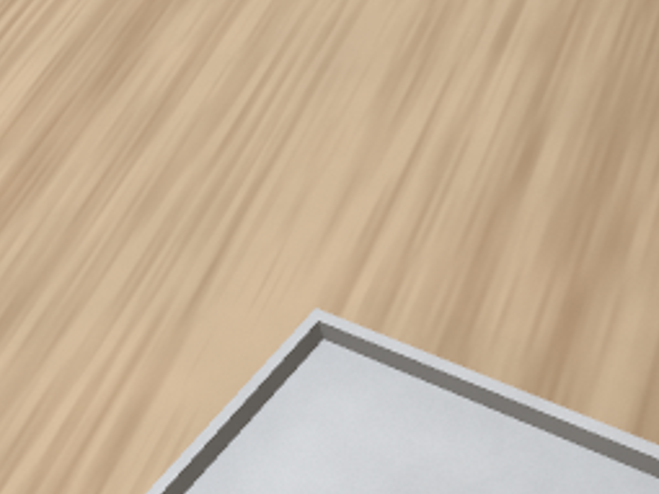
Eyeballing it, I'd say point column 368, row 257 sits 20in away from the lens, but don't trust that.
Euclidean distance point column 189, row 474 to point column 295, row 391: 1.5in.
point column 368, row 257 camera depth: 14.9in.
